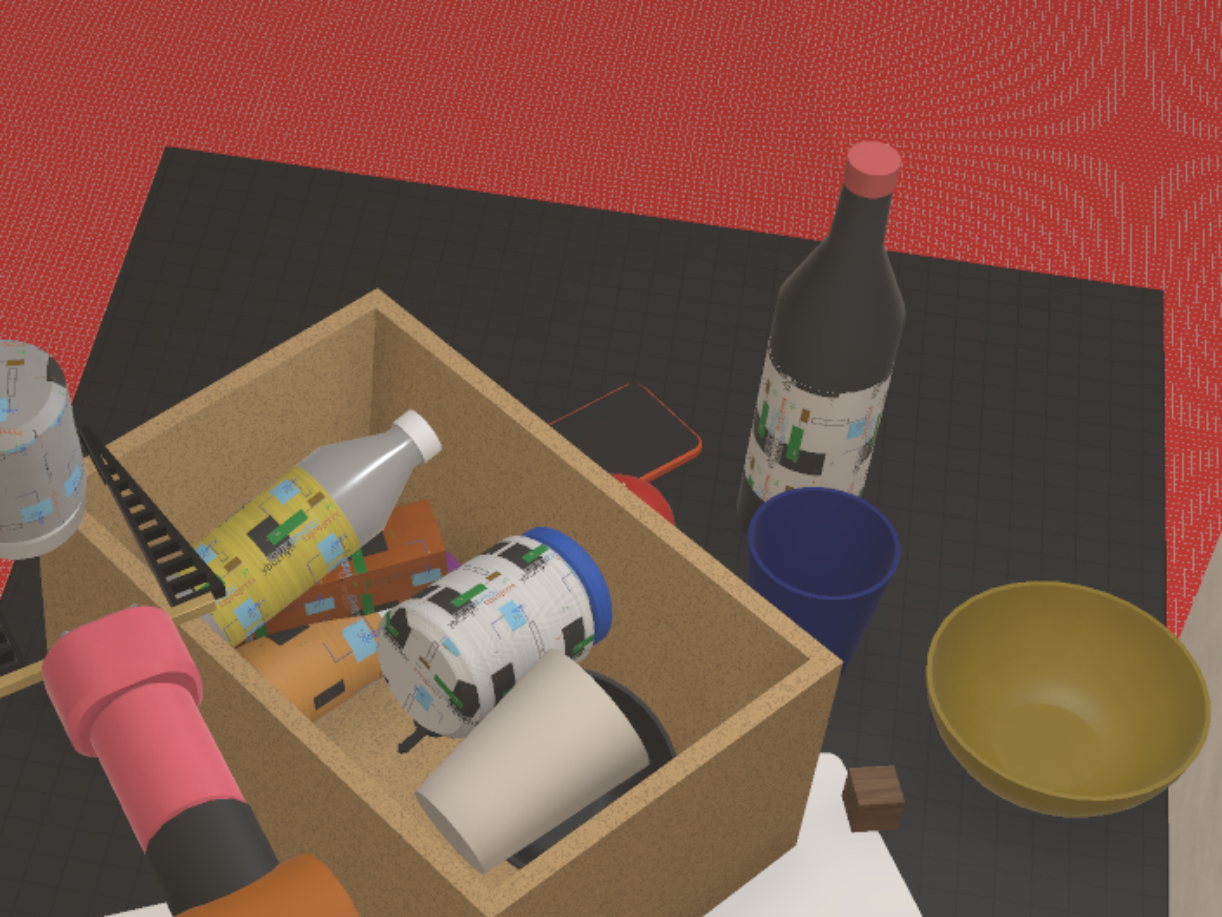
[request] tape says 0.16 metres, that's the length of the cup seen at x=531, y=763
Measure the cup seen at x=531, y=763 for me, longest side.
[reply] 0.16 metres
